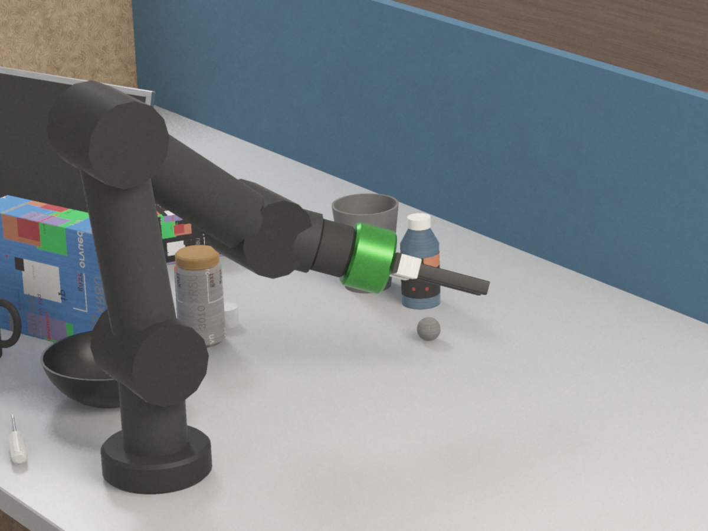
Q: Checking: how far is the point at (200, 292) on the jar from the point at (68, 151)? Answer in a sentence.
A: I get 0.51 m.
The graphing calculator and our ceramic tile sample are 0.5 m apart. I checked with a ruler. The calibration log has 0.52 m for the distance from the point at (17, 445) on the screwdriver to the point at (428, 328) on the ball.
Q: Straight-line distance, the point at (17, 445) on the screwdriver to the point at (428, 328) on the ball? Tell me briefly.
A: Using the given value, 0.52 m.
